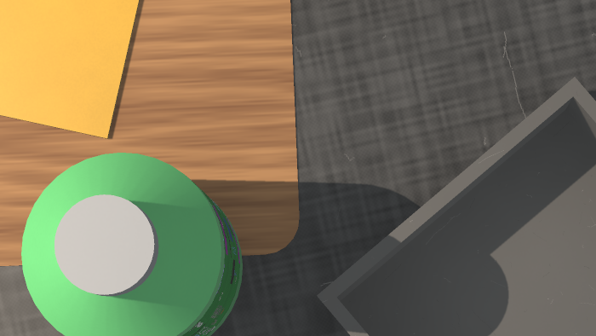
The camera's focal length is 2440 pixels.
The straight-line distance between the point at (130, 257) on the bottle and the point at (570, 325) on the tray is 200 mm.
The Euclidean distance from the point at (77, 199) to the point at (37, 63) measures 134 mm.
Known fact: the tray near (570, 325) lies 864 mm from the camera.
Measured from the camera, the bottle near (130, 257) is 731 mm away.
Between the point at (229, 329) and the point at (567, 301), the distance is 121 mm.
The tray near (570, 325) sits 864 mm from the camera.
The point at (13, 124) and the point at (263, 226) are 98 mm apart.
